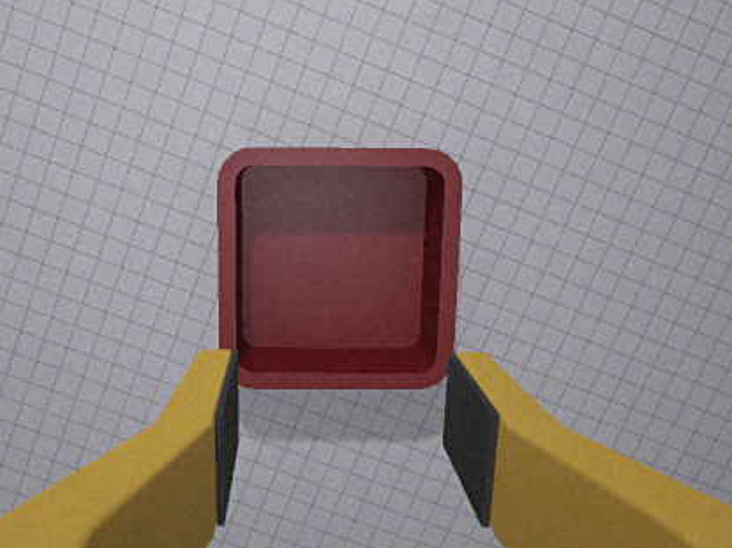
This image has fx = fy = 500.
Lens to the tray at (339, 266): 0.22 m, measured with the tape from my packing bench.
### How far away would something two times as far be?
0.44 m

